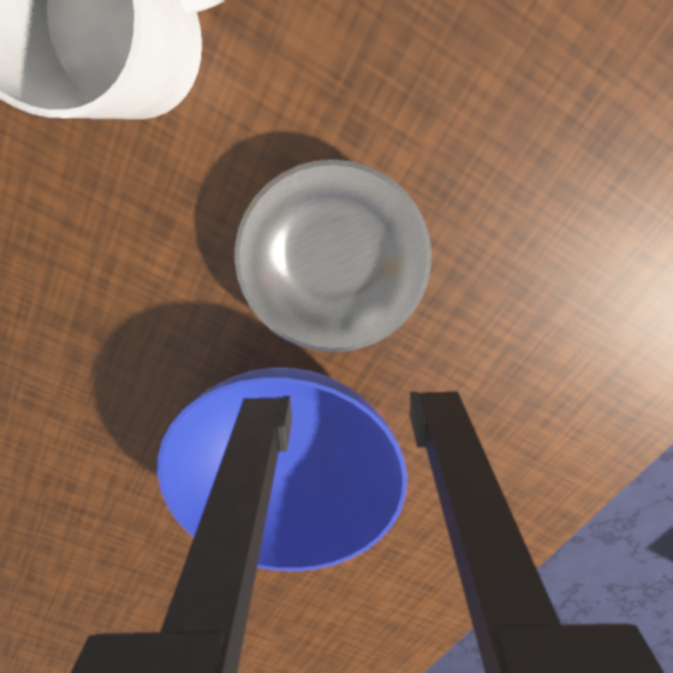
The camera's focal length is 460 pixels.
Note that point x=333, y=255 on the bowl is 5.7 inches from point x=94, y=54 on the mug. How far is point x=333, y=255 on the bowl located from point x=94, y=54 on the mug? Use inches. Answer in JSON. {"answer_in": 5.7}
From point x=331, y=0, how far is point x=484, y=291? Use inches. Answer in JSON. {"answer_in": 6.3}
